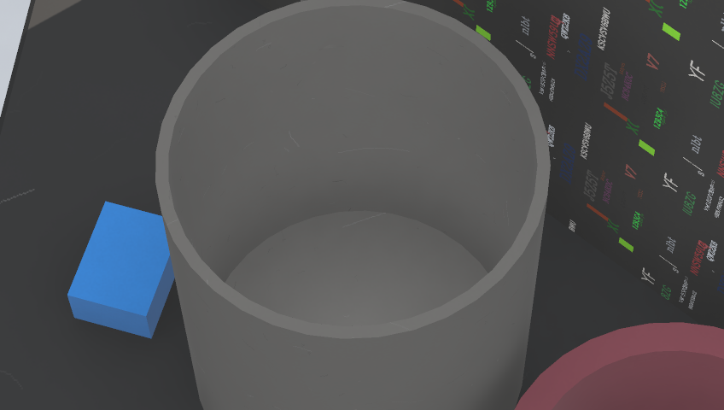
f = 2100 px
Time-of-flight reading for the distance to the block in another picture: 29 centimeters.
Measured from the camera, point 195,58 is 62 centimeters away.
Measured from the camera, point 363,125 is 55 centimeters away.
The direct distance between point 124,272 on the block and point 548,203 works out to 12 centimeters.
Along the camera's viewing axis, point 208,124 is 51 centimeters out.
